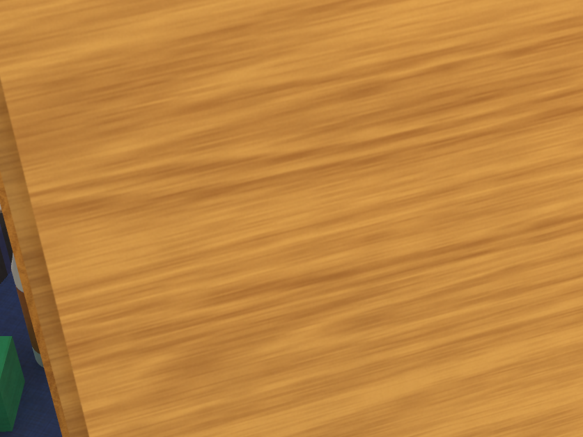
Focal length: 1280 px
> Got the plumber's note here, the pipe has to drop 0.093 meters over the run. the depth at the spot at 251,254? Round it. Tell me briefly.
0.38 meters.
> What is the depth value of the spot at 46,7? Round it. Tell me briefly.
It's roughly 0.31 meters from the lens.
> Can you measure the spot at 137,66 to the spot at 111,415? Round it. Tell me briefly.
That's roughly 0.12 meters.
